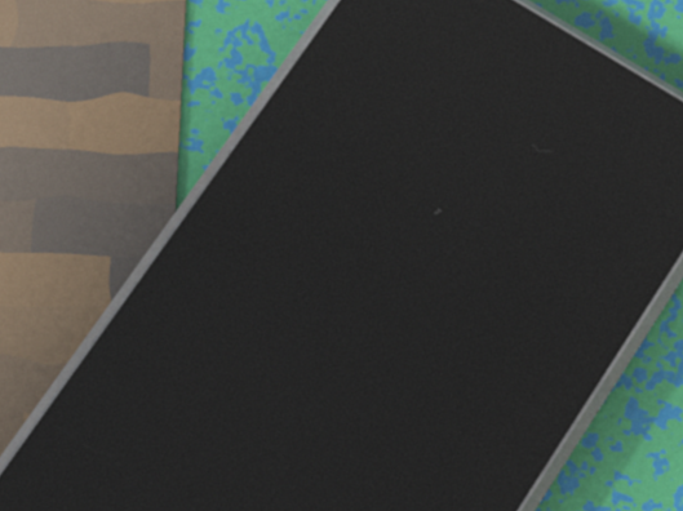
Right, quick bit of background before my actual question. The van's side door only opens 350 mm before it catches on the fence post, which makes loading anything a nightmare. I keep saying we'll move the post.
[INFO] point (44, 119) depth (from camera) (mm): 323
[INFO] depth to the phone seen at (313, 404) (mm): 301
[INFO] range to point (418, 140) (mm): 313
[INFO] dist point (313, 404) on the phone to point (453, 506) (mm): 25
